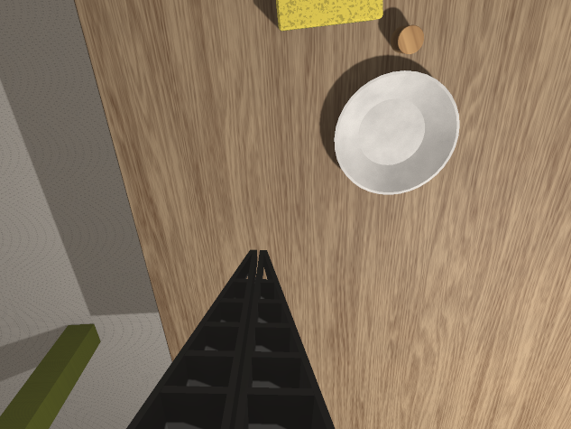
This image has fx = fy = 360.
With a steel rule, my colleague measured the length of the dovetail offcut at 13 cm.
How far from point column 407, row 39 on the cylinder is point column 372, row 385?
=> 54.5 cm.
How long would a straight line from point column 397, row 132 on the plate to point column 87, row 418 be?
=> 221.9 cm.
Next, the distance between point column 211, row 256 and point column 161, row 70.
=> 24.7 cm.
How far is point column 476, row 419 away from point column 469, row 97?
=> 59.7 cm.
